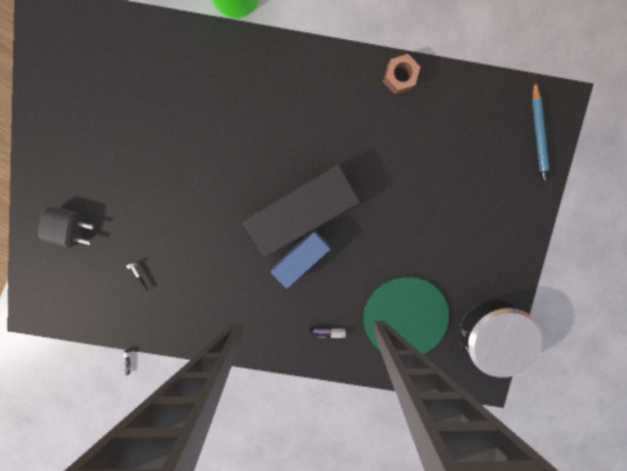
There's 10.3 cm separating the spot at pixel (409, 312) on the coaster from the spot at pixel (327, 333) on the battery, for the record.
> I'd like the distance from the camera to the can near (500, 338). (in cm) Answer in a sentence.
The depth of the can near (500, 338) is 36.6 cm.
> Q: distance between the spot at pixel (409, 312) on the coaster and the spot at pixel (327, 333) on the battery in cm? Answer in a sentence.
Between the spot at pixel (409, 312) on the coaster and the spot at pixel (327, 333) on the battery, the distance is 10.3 cm.
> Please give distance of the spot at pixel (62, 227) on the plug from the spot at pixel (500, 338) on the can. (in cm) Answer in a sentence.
From the spot at pixel (62, 227) on the plug to the spot at pixel (500, 338) on the can it is 50.9 cm.
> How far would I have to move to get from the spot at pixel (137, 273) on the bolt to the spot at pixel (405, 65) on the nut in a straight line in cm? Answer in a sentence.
The straight-line distance between the spot at pixel (137, 273) on the bolt and the spot at pixel (405, 65) on the nut is 38.7 cm.
